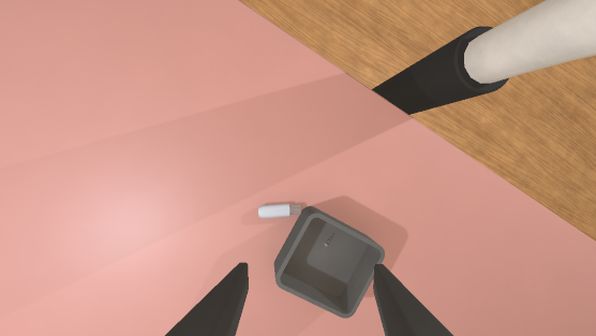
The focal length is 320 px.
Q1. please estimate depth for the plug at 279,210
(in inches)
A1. 16.1 inches

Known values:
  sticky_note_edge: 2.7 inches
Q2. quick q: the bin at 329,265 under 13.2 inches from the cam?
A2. nope

